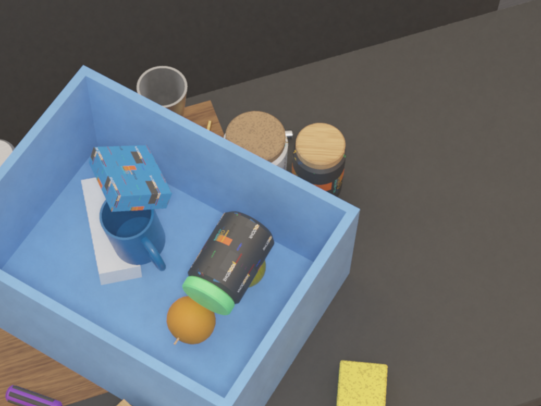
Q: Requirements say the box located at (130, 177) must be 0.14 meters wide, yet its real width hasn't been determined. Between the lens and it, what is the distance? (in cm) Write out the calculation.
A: Actual size ≈ 8.0 cm
Edges: (97, 179), (162, 175)
Size in pixels = √((162 − 97)² + (179 − 175)²) = 65 px
Focal length ≈ 1330 px
Depth = focal length × actual size ÷ size in pixels = 1330 × 8.0 ÷ 65 = 163.7 cm
